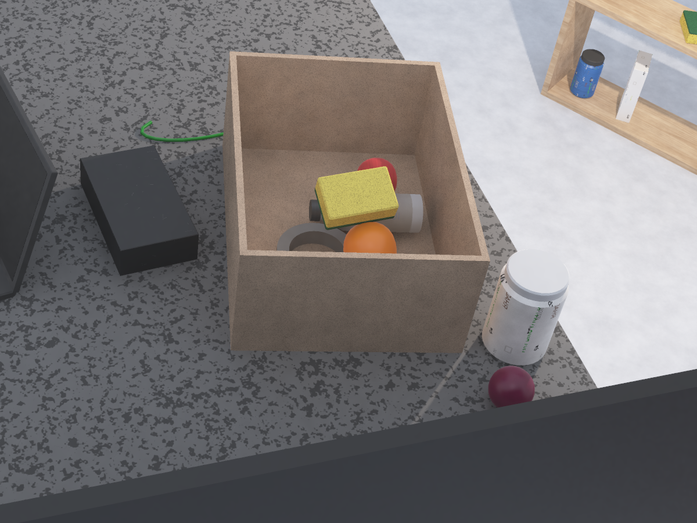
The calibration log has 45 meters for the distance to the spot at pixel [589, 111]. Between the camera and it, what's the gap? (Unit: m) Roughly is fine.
I think there's been a mix-up: it looks like 3.3 meters, not 45 meters.
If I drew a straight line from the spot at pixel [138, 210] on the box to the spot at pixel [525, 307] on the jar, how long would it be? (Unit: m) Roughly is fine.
Around 0.5 meters.
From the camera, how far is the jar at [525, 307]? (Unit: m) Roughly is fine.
Depth: 1.5 meters.
